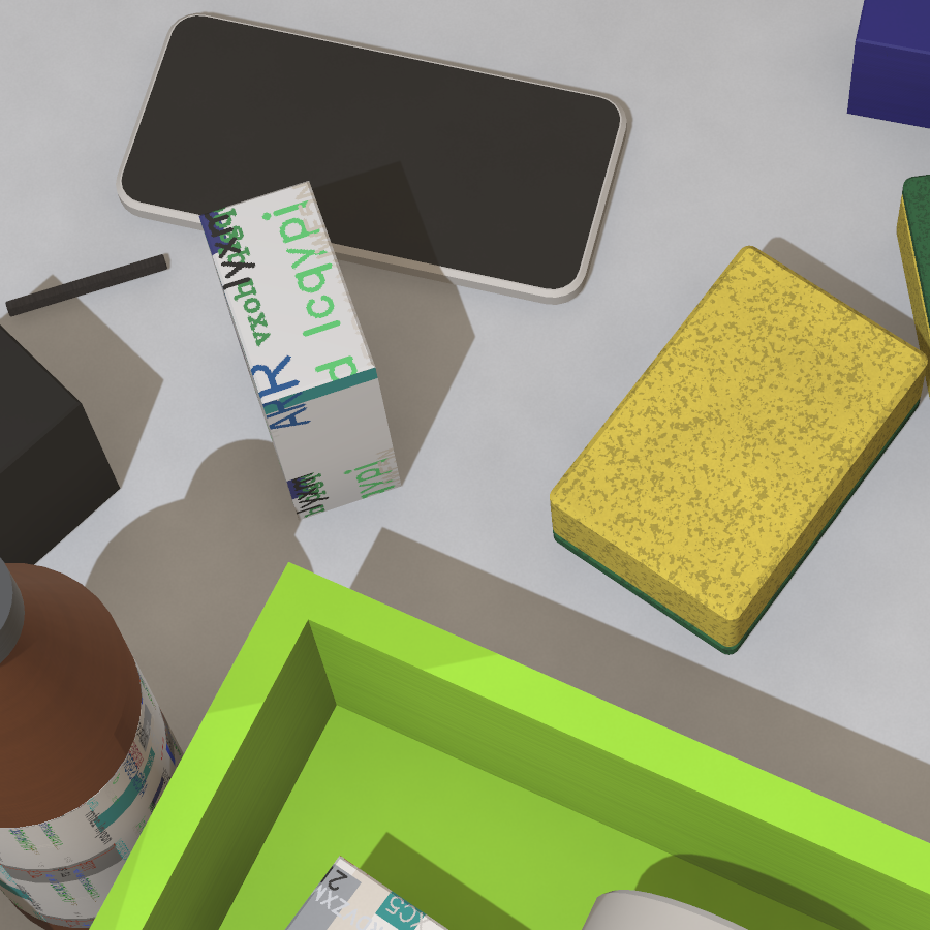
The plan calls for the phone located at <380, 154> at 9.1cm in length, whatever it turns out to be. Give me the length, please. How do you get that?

Distance ≈ 89.0 cm
Edges: (142, 107), (606, 206)
Apparent span = √((606 − 142)² + (206 − 107)²) = 474 px
Focal length ≈ 2900 px
Physical span = distance × apparent span / focal length = 89.0 × 474 / 2900 = 14.5 cm
